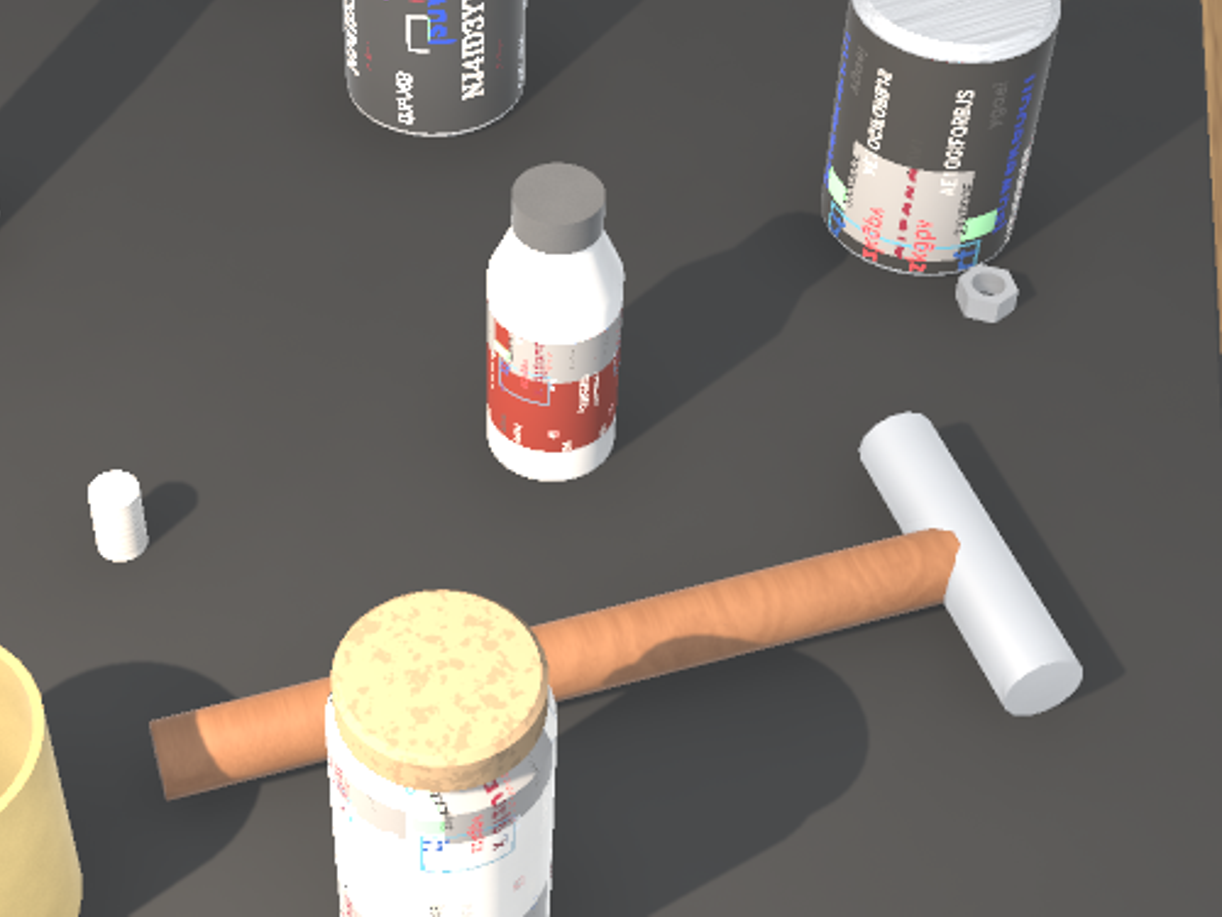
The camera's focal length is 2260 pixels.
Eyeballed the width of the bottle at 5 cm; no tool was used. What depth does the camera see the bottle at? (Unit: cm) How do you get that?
Physical size ≈ 4.3 cm
Edge pixels: (491, 321), (620, 324)
Size in the image = √((620 - 491)² + (324 - 321)²) = 129 px
Distance from the camera = focal length × physical size / size in the image = 2260 × 4.3 / 129 = 75.3 cm
